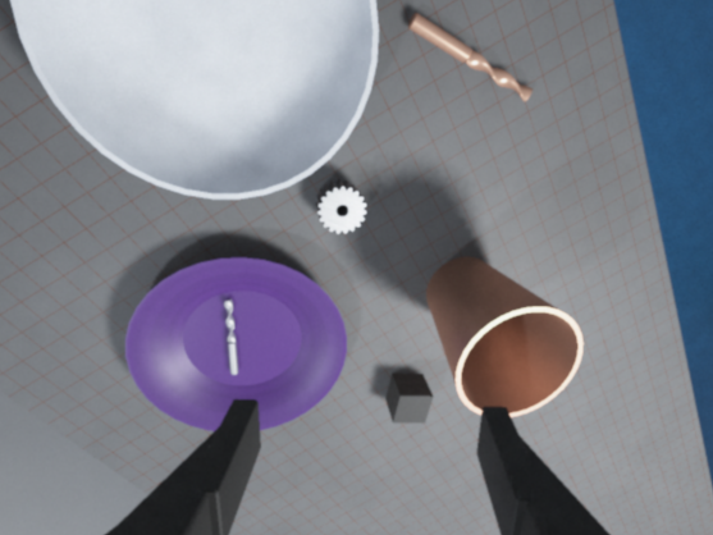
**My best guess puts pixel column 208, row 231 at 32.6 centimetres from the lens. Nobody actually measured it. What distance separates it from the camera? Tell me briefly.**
I'd say 30.5 centimetres.

